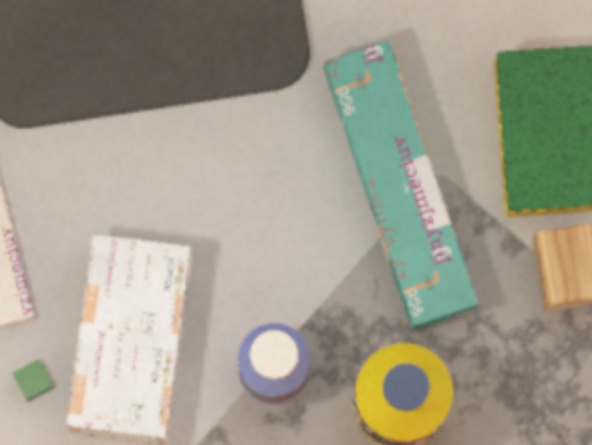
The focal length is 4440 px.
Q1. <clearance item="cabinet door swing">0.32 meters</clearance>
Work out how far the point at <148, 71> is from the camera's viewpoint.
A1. 2.98 meters.

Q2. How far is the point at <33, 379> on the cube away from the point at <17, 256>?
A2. 0.08 meters.

